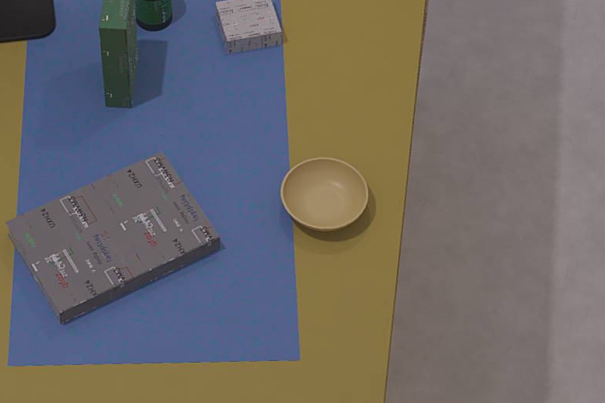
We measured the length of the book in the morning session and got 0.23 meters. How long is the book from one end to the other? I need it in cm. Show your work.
Physical size ≈ 23.0 cm (as stated)
No estimate is needed, so the answer is 23.0 cm.
